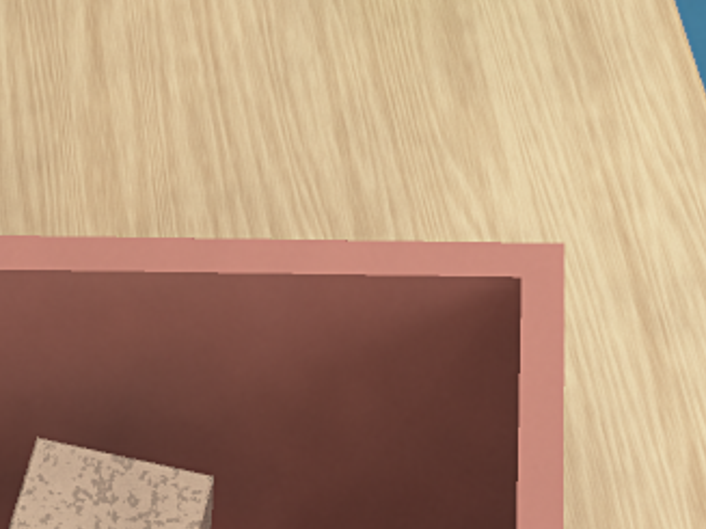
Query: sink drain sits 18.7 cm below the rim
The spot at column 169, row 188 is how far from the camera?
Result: Approximately 81.7 cm
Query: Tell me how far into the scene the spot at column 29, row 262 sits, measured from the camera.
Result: Approximately 58.6 cm
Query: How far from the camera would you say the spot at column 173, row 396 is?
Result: Approximately 63.1 cm
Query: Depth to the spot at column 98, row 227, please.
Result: Approximately 80.8 cm
